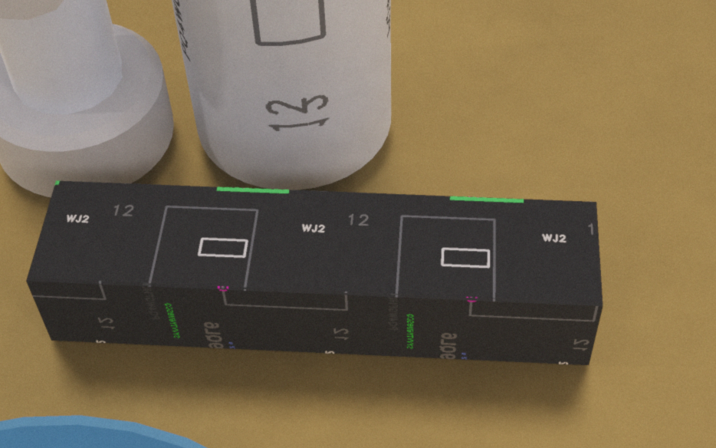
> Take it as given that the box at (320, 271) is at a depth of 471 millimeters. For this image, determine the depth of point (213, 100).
519 millimeters
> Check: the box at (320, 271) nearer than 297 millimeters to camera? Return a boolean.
false
